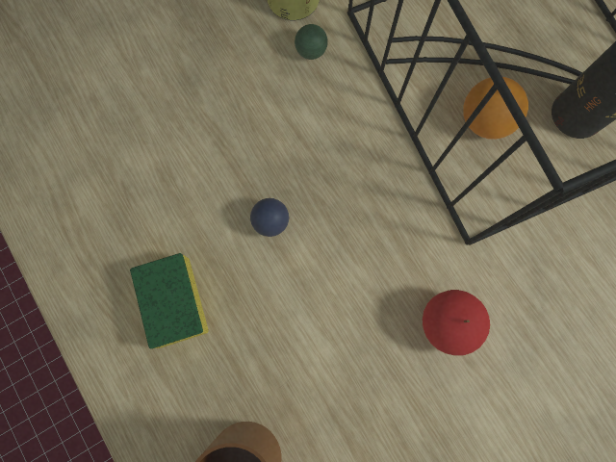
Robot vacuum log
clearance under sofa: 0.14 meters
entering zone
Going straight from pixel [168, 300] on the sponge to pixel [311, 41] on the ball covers 0.33 meters.
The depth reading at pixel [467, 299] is 0.49 meters.
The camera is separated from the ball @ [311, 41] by 0.57 meters.
